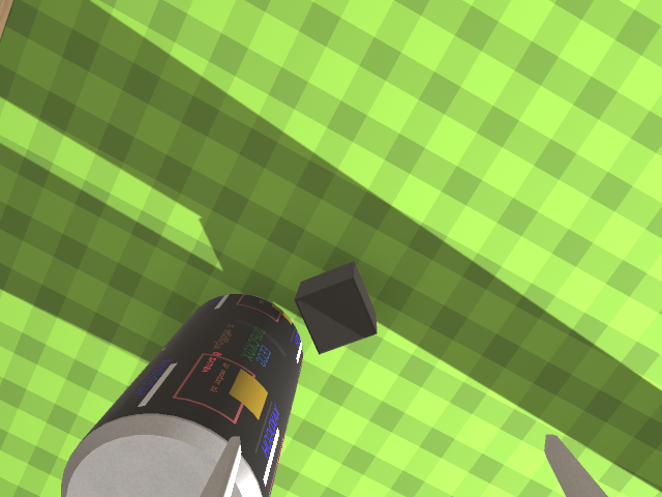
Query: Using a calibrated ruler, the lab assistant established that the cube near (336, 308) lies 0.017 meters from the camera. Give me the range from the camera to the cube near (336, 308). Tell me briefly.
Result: About 0.238 meters, going by the photo. Is 0.017 meters a typo?
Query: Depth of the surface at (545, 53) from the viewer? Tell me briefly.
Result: Roughly 0.234 meters from the viewpoint.
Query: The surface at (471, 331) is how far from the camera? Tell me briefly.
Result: About 0.269 meters.
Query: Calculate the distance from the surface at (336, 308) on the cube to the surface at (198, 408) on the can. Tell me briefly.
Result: ~0.09 meters
